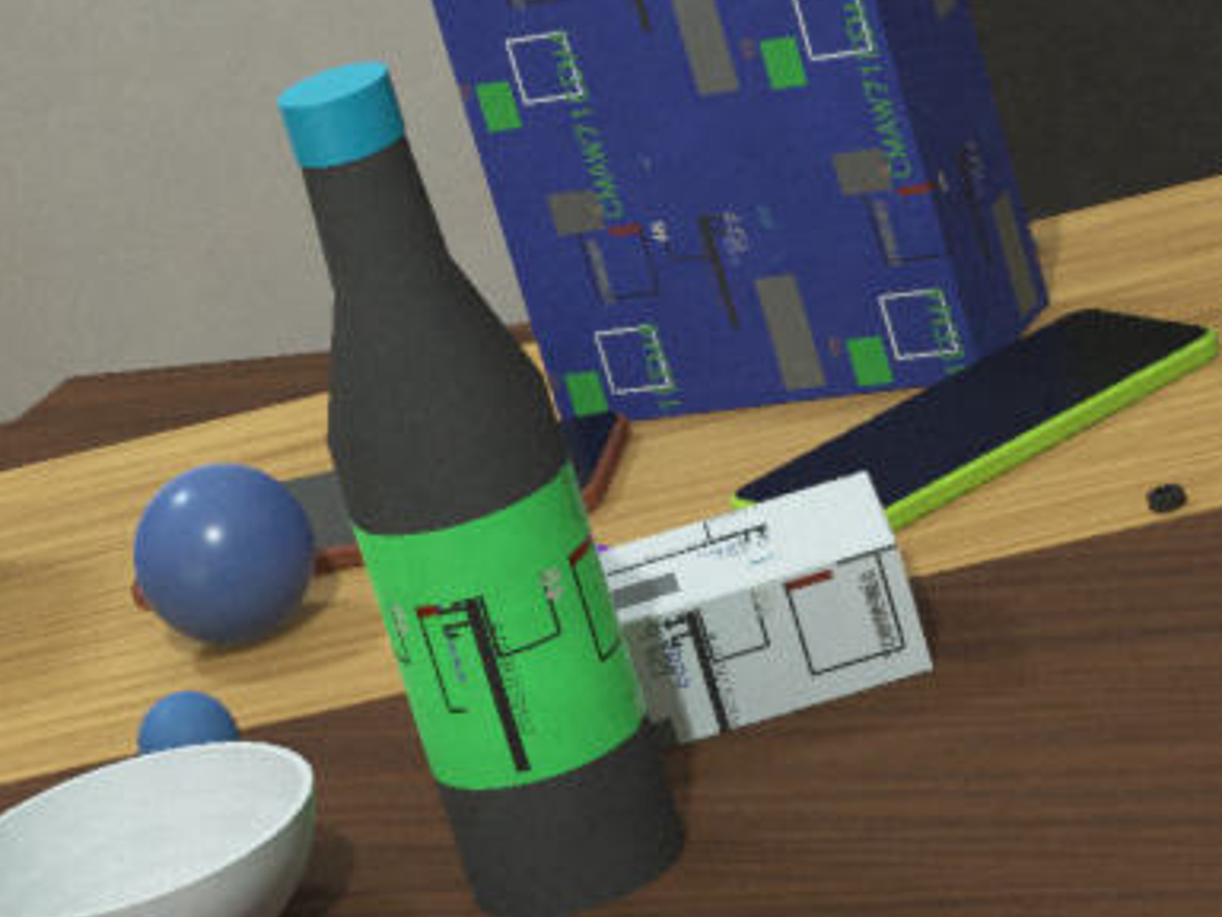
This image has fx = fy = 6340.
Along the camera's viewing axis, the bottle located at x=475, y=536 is 5.5 feet out.
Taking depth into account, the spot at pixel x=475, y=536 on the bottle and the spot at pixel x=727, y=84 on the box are 1.2 feet apart.
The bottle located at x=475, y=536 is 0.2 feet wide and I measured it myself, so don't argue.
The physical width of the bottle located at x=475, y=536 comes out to 0.2 feet.
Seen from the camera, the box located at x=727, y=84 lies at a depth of 6.7 feet.
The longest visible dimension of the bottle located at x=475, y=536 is 0.8 feet.
